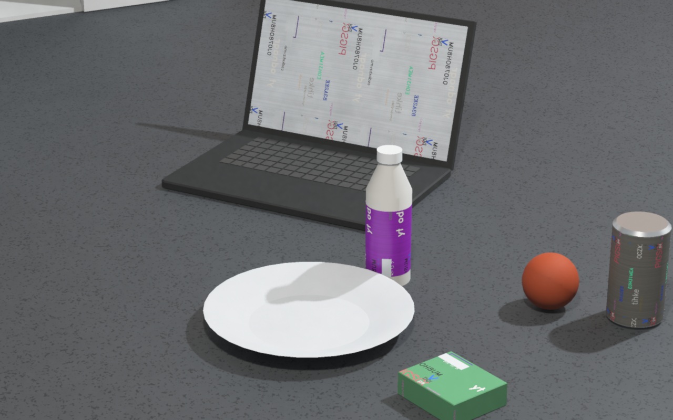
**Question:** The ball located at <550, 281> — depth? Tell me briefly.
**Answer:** About 1.87 m from the camera.

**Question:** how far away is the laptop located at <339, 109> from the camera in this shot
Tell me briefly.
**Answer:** Close to 2.36 m.

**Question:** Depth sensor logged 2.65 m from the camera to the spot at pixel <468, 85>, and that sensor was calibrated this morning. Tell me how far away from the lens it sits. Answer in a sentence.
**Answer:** The depth is 2.65 m.

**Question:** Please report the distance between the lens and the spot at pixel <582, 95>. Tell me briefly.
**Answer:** Depth: 2.61 m.

